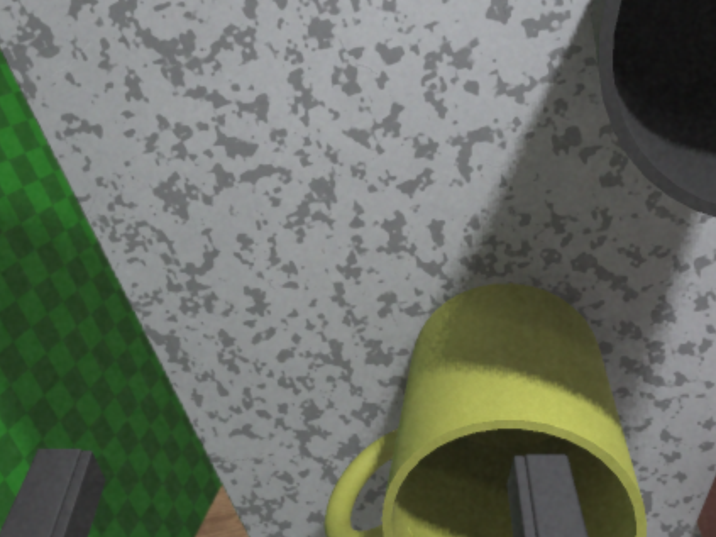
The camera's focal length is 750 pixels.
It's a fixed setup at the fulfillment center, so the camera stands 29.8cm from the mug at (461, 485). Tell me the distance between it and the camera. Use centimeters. 29.8
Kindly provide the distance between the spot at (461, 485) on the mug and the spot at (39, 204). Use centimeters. 55.8
